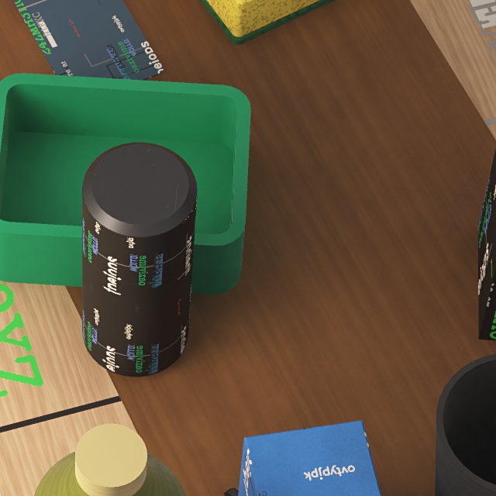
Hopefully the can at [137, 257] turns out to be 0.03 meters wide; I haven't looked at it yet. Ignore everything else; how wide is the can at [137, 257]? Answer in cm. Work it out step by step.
Distance ≈ 125.9 cm
Edges: (82, 259), (192, 259)
Size in pixels = 192 - 82 = 110 px
Focal length ≈ 2670 px
Real size = distance * size in pixels / focal length = 125.9 * 110 / 2670 = 5.2 cm
